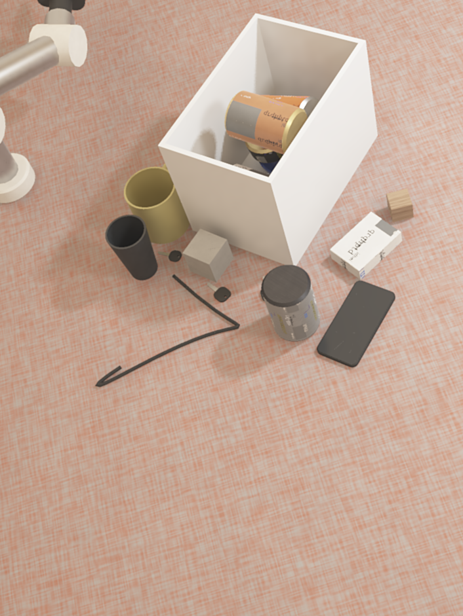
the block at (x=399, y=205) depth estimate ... 5.1 feet.
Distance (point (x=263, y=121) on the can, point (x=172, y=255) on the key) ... 1 foot.
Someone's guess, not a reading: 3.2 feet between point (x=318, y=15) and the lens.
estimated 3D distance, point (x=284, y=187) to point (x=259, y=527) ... 1.6 feet.
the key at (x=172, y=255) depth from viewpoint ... 5.4 feet.
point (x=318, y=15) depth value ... 6.2 feet.
